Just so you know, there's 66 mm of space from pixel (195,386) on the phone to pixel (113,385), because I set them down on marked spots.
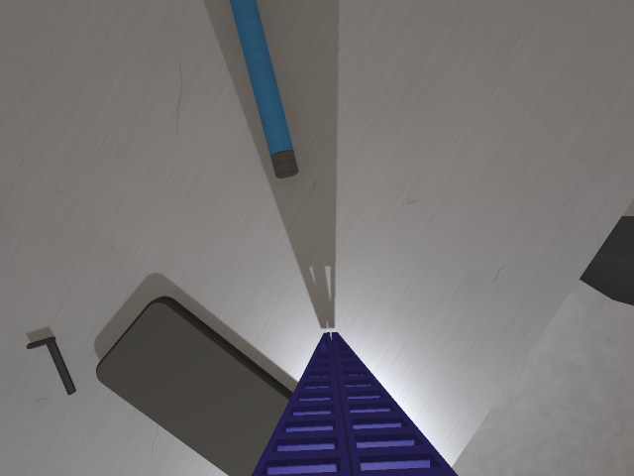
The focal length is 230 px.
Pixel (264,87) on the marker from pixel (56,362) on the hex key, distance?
276 mm
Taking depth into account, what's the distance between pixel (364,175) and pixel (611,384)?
2133 mm
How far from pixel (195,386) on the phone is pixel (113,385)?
66 mm
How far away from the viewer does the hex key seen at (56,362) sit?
192 mm
